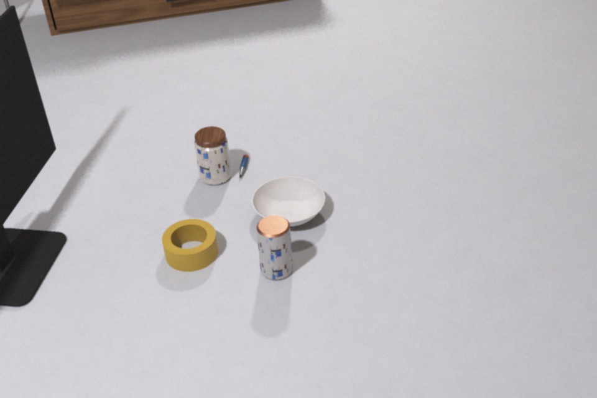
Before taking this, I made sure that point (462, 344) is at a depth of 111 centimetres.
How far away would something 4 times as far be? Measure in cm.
444 centimetres.
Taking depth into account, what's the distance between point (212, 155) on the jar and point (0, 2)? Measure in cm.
Approx. 112 centimetres.
